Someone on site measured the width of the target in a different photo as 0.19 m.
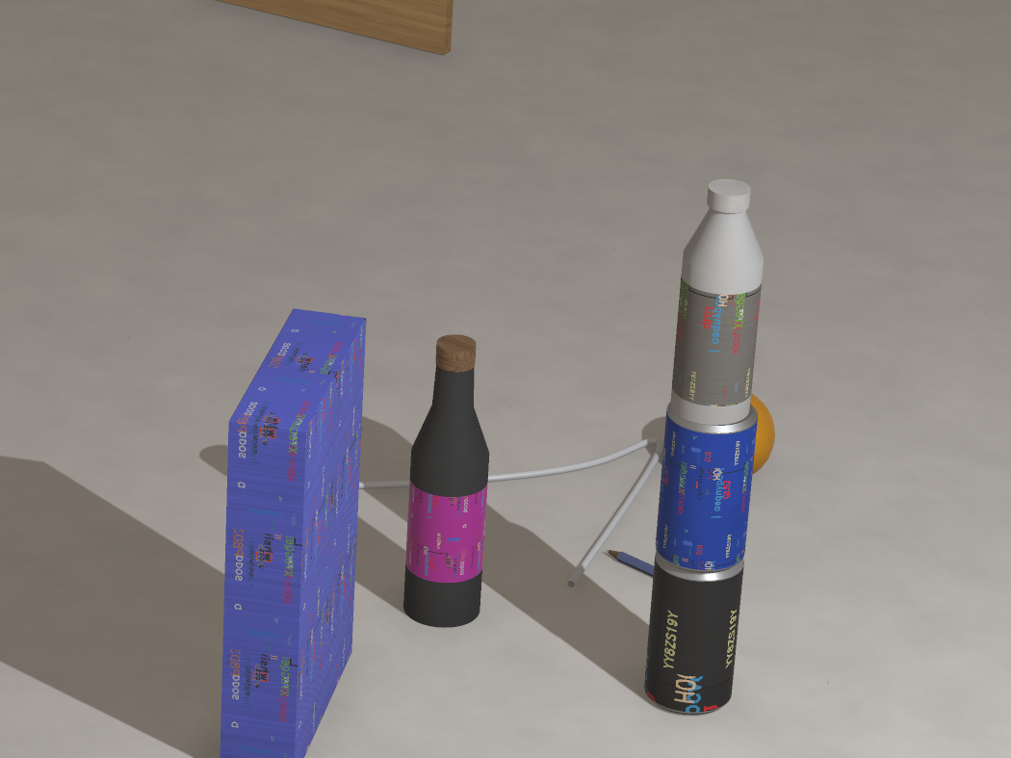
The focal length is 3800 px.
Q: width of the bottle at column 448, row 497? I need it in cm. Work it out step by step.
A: Depth ≈ 290.1 cm
Opposite edges: (409, 479), (487, 483)
Span in the image = √((487 − 409)² + (483 − 479)²) = 78 px
Physical span = depth × span in the image / focal length = 290.1 × 78 / 3800 = 6.0 cm
